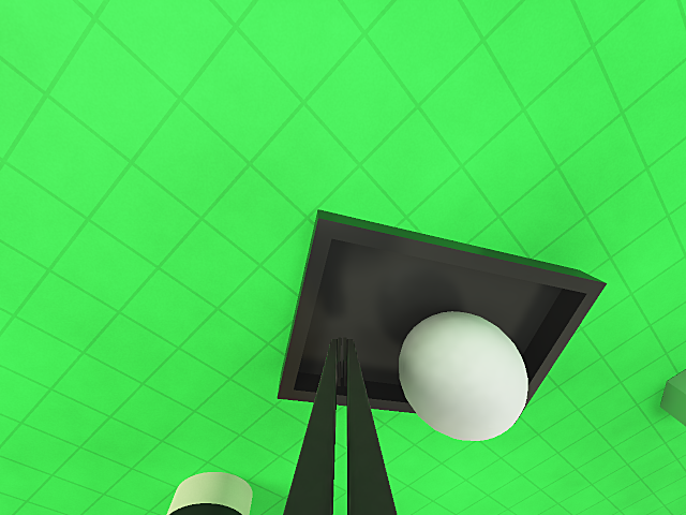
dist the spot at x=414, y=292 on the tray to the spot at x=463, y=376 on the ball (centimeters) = 4
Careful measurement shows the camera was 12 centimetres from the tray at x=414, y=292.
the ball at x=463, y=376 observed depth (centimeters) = 9
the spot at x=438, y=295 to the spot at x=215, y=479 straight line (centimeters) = 15
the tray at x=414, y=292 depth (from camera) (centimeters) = 12
